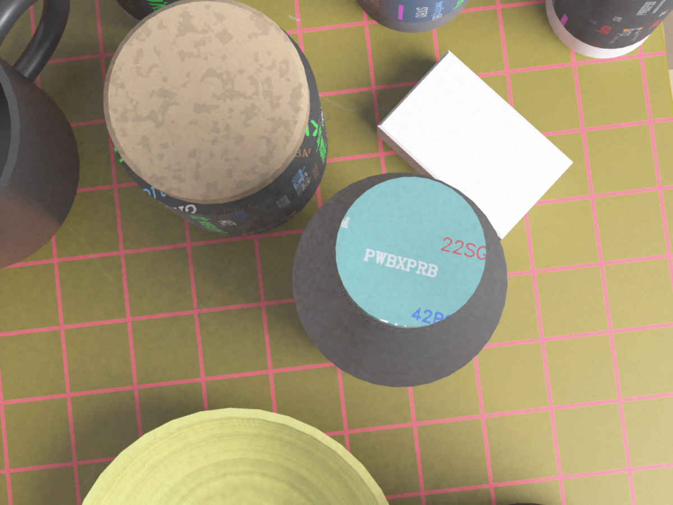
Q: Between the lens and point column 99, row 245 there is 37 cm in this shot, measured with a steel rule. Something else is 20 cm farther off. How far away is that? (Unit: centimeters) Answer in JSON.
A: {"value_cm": 57}
